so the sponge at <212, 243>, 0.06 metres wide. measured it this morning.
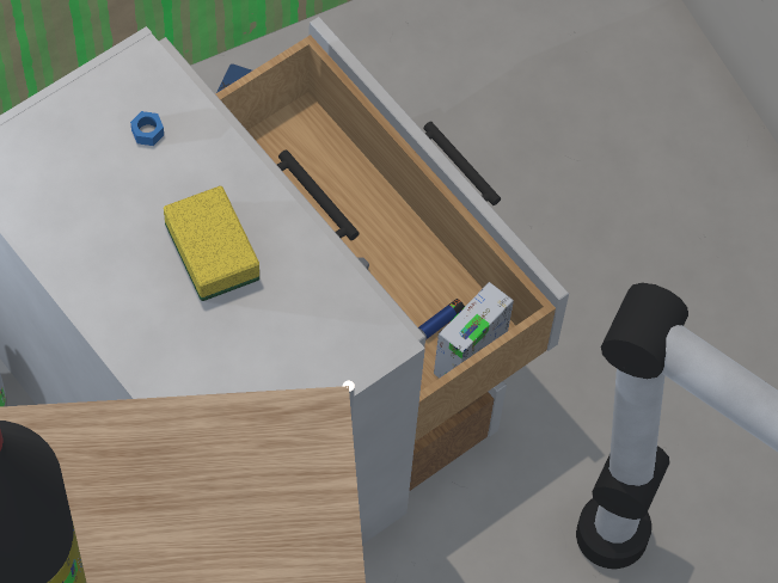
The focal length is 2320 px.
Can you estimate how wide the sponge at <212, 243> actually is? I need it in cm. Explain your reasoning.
Actual size = 6.0 cm (given)
So the width is 6.0 cm.
